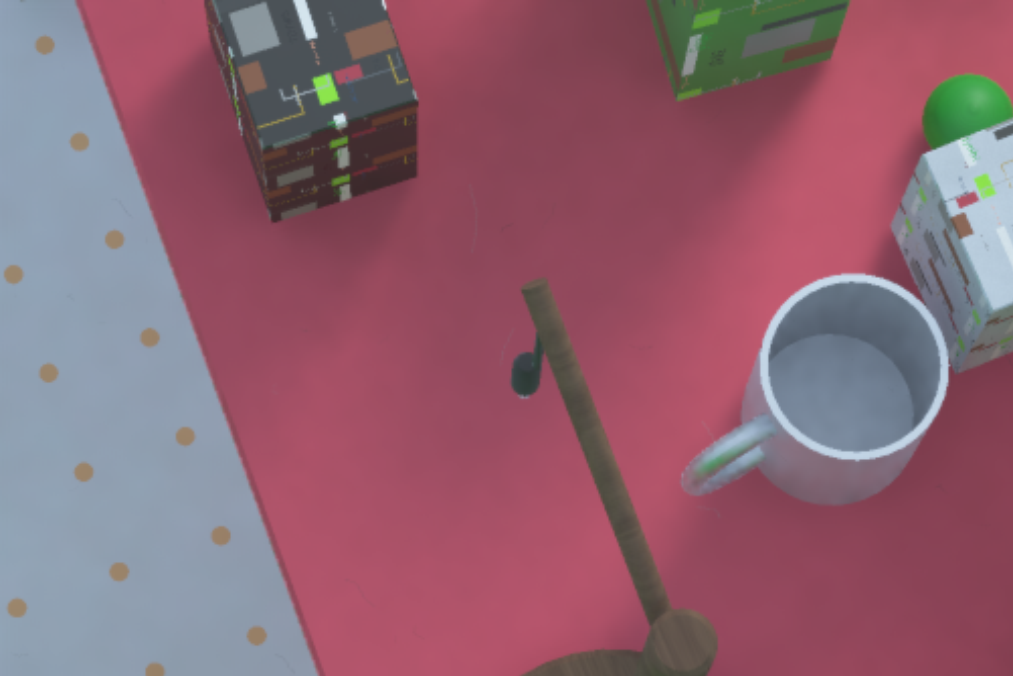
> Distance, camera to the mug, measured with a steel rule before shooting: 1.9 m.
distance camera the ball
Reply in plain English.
Seen from the camera, the ball lies at a depth of 1.89 m.
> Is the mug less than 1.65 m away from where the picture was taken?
no
